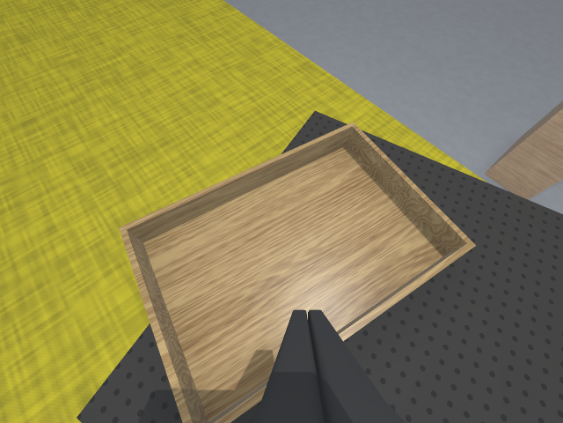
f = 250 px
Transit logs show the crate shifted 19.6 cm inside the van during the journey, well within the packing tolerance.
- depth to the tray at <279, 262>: 22.4 cm.
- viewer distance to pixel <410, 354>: 19.5 cm.
